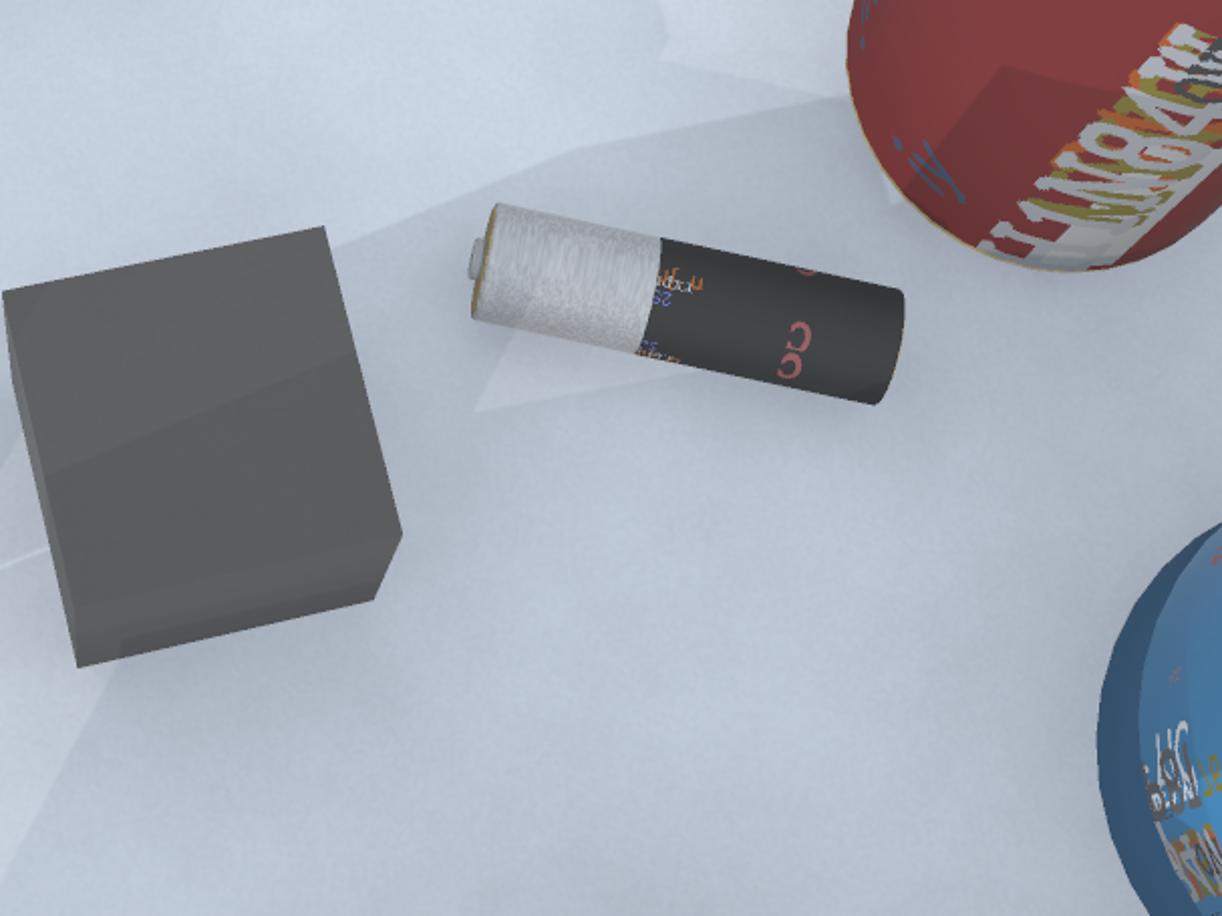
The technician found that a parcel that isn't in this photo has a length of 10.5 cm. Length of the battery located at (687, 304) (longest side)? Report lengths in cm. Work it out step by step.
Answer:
Distance ≈ 33.9 cm
Edges: (472, 258), (899, 349)
Span in pixels = √((899 - 472)² + (349 - 258)²) = 437 px
Focal length ≈ 2880 px
Real span = distance · span in pixels / focal length = 33.9 · 437 / 2880 = 5.1 cm
